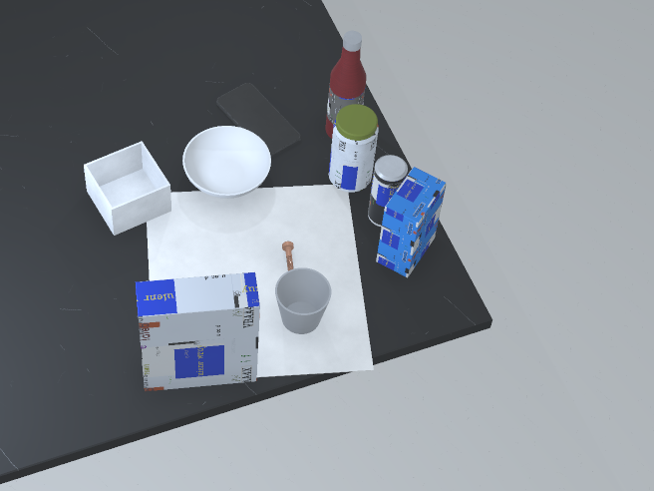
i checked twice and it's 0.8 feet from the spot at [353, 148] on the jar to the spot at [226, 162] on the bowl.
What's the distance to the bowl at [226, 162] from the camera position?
That's 8.1 feet.
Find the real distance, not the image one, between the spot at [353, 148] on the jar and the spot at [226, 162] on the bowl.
Straight line: 0.8 feet.
